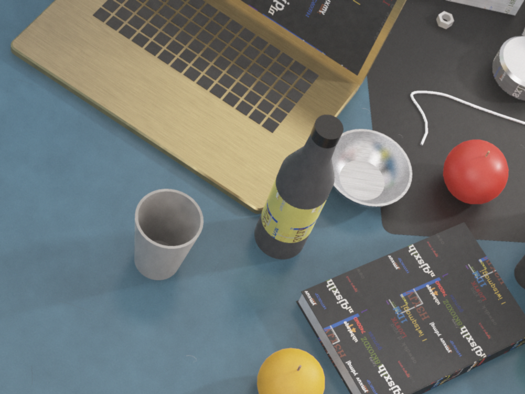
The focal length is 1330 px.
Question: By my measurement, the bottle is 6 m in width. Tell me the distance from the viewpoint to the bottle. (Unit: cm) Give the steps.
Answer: 6 m can't be right, so I'll go by the picture.
Physical size ≈ 5.9 cm
Edge pixels: (277, 174), (327, 198)
Size in pixels = √((327 - 277)² + (198 - 174)²) = 55 px
Distance from the camera = focal length × physical size / size in pixels = 1330 × 5.9 / 55 = 142.7 cm
